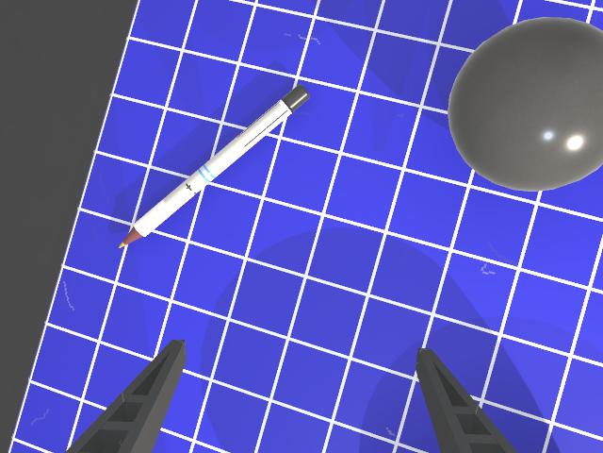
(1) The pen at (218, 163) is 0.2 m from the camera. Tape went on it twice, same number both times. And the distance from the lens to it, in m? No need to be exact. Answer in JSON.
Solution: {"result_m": 0.2}
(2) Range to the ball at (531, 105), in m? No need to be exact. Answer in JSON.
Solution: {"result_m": 0.14}
